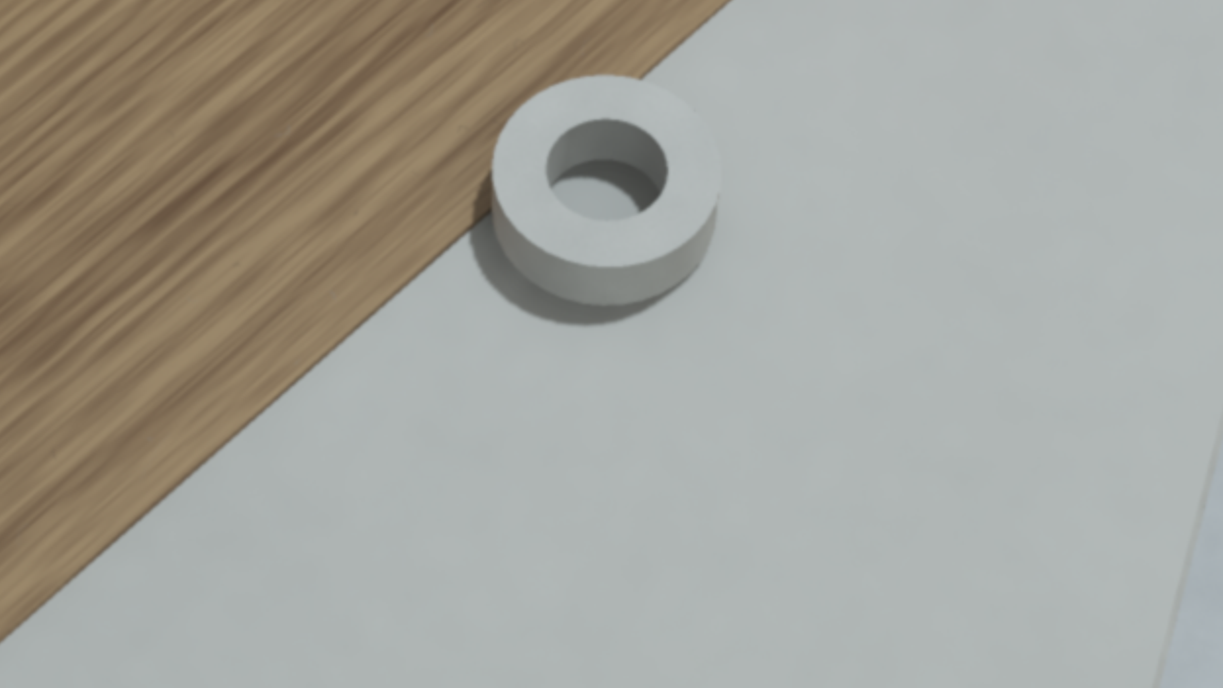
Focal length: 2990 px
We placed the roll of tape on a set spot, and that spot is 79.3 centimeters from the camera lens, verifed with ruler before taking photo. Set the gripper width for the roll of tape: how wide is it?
5.9 centimeters

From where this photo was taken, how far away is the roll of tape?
79.3 centimeters

